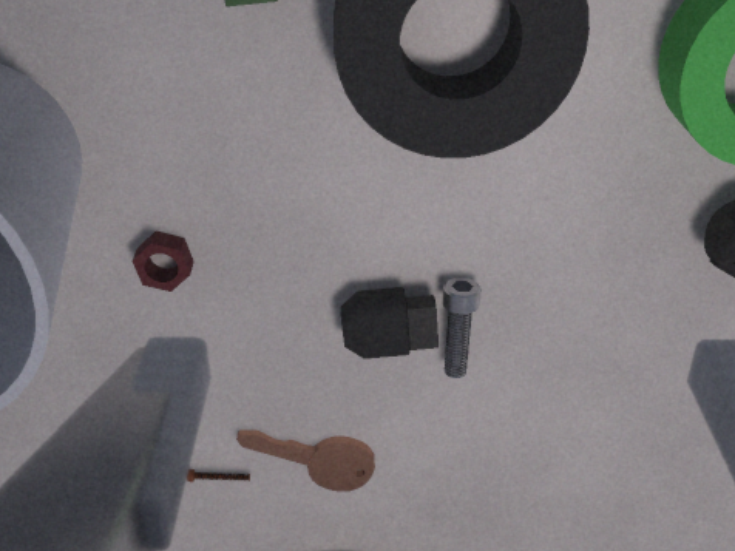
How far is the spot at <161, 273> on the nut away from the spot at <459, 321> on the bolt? 9.8 centimeters.
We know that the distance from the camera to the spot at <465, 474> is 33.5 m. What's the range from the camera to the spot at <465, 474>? About 33.5 centimeters, going by the photo. Is 33.5 m a typo?
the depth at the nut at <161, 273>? 27.8 centimeters.
